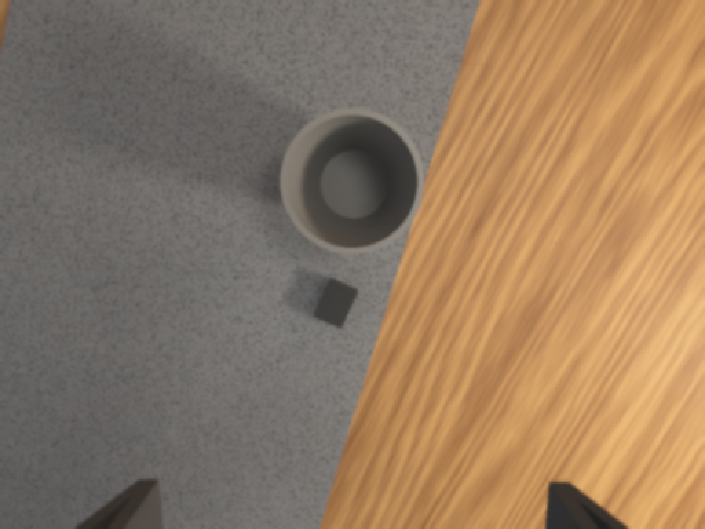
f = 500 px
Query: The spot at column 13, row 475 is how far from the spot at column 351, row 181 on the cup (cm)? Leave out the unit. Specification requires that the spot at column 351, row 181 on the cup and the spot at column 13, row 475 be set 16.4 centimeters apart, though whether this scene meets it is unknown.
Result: 30.5
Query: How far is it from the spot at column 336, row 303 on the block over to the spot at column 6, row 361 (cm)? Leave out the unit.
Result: 22.4
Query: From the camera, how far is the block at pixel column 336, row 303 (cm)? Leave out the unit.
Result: 31.1
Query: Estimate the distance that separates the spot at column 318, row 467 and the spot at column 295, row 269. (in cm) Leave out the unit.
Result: 13.6
